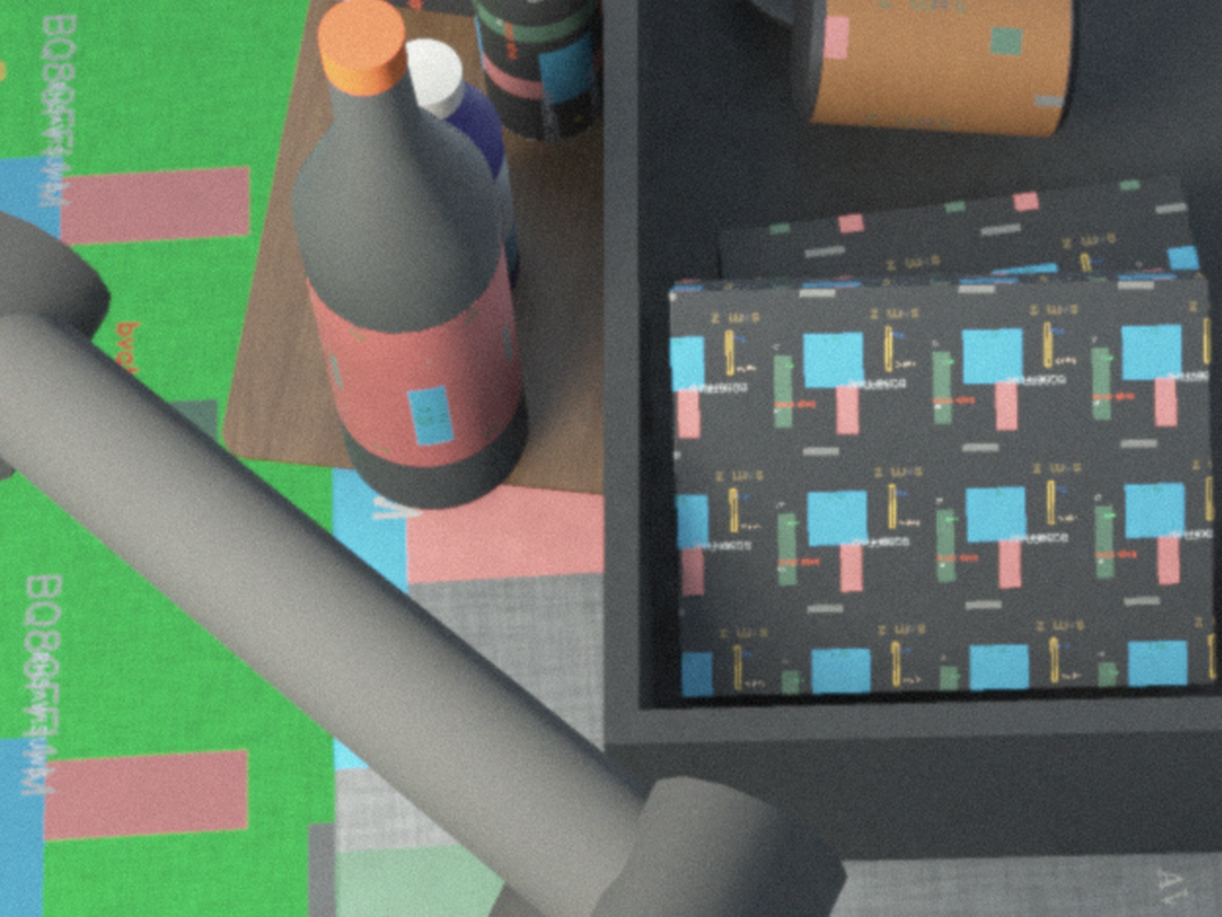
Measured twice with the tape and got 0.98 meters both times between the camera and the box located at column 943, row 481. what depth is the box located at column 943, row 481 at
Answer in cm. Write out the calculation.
Depth ≈ 98.0 cm, as given
Answer: 98.0 cm
